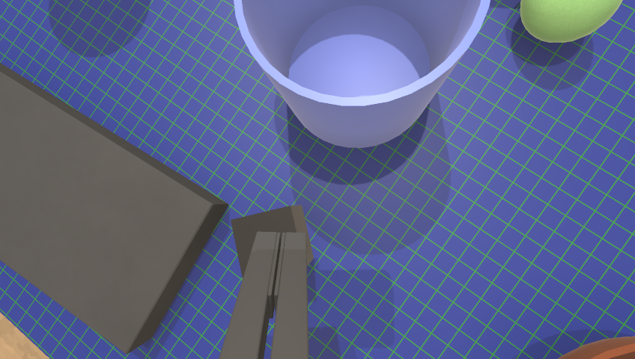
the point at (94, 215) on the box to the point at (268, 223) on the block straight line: 11 centimeters
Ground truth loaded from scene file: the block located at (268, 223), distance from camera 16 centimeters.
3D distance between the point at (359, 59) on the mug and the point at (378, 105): 9 centimeters
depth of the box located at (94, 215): 18 centimeters
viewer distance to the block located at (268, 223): 16 centimeters
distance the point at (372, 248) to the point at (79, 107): 22 centimeters
